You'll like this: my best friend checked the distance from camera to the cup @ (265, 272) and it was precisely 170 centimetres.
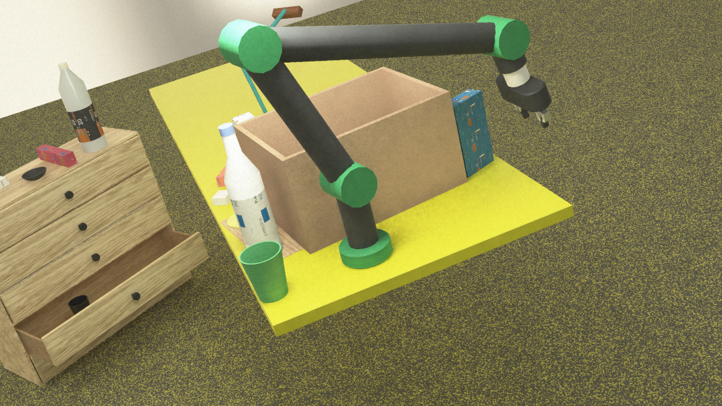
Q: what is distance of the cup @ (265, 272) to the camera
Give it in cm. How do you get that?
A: Distance from the camera ≈ 170.0 cm (given)
No estimate is needed, so the answer is 170.0 cm.
